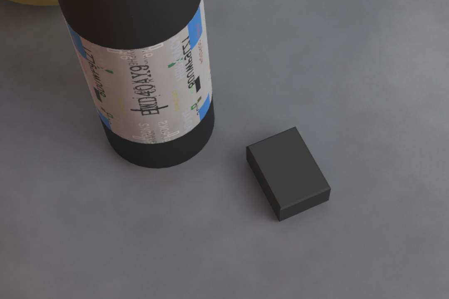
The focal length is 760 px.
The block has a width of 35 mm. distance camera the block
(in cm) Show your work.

Actual span = 3.5 cm (from the question)
Opposite edges: (261, 187), (314, 159)
Span in the image = √((314 − 261)² + (187 − 159)²) = 60 px
Distance = focal length × actual span / span in the image = 760 × 3.5 / 60 = 44.3 cm
